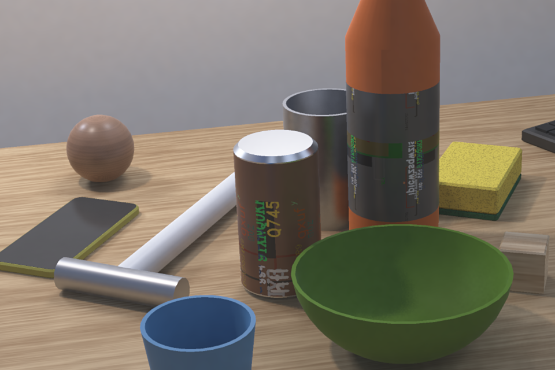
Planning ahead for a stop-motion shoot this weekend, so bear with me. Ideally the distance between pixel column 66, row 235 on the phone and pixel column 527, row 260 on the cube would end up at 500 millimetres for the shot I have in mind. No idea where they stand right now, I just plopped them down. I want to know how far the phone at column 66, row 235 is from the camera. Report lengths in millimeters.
Approx. 1067 millimetres
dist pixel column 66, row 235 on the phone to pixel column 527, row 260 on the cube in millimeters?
Approx. 402 millimetres
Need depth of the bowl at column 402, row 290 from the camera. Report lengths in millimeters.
Approx. 935 millimetres
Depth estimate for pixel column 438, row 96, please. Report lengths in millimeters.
Approx. 972 millimetres
